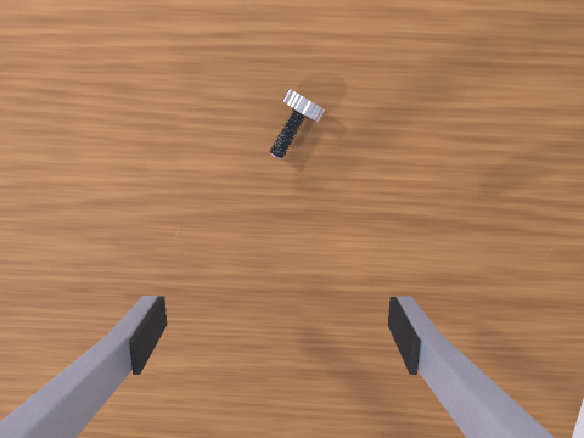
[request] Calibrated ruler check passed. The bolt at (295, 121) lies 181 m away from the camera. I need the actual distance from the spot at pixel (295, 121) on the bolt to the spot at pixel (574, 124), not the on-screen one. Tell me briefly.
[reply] Around 132 millimeters, point to point.
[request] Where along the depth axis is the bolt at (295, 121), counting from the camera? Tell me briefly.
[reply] That 181 m doesn't fit this picture. I'd estimate 181 millimeters.
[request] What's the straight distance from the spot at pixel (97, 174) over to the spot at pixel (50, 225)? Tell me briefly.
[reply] Approximately 39 millimeters.
